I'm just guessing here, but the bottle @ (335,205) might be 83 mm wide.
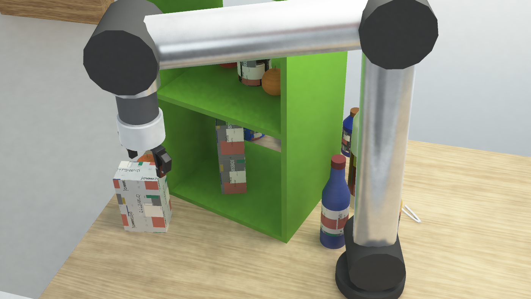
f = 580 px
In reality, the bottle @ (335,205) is 57 mm wide.
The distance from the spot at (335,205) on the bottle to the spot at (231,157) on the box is 285 mm.
